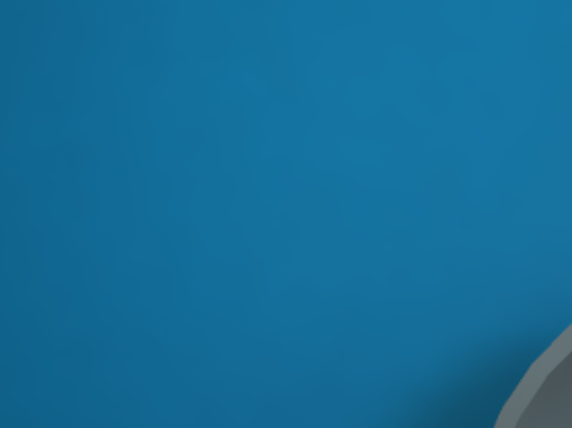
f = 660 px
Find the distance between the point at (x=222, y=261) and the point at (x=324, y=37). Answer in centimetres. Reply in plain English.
Straight-line distance, the point at (x=222, y=261) to the point at (x=324, y=37): 6.9 cm.
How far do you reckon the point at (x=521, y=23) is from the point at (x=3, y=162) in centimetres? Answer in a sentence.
The Euclidean distance from the point at (x=521, y=23) to the point at (x=3, y=162) measures 15 cm.
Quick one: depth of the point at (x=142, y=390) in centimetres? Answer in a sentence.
Relative to the camera, the point at (x=142, y=390) sits at a depth of 16.6 cm.
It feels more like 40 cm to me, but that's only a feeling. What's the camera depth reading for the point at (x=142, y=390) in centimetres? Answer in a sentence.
The range from the camera to the point at (x=142, y=390) is 16.6 cm.
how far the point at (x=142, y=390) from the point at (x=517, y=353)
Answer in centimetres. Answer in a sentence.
Measured point to point, the point at (x=142, y=390) and the point at (x=517, y=353) are 8.7 cm apart.
